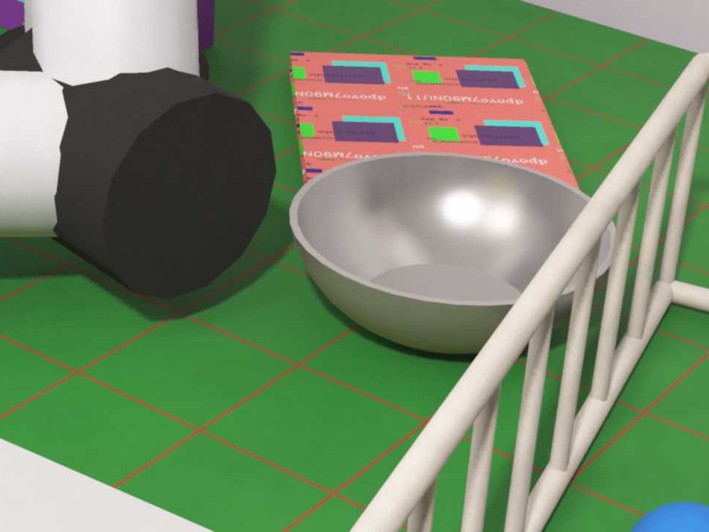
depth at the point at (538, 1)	109.5 cm.
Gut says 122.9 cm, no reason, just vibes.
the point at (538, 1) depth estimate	109.5 cm.
